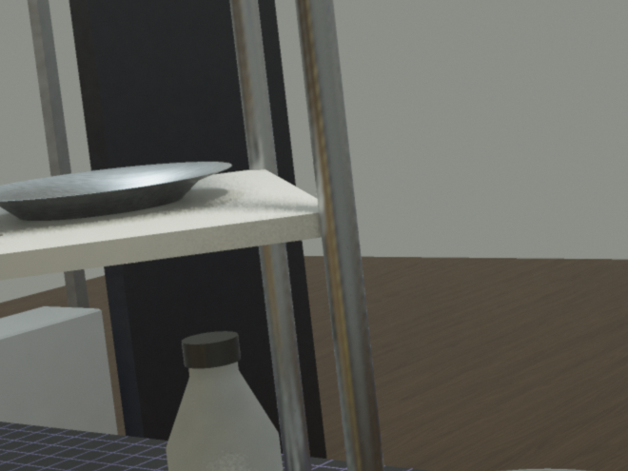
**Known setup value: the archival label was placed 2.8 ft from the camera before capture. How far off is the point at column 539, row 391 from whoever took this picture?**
I'd estimate 12.8 ft.

